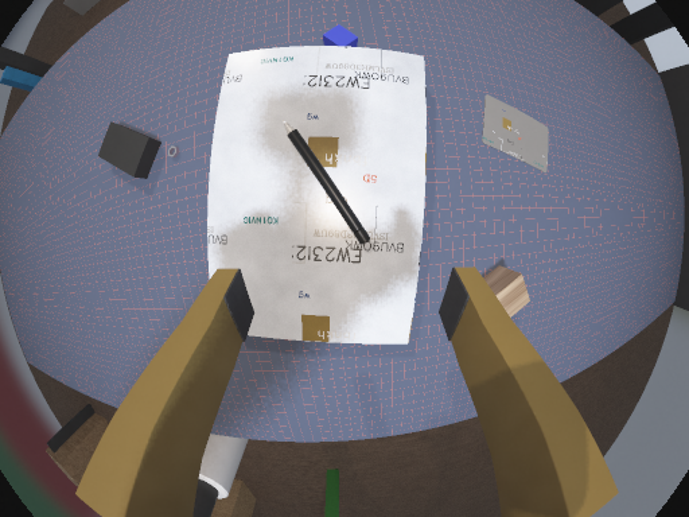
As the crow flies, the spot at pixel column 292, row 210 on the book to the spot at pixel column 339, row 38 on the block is 6in.
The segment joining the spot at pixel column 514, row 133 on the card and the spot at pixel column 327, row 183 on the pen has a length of 7in.
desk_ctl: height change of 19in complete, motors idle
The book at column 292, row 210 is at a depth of 6in.
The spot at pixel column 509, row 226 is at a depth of 8in.
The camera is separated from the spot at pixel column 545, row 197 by 8in.
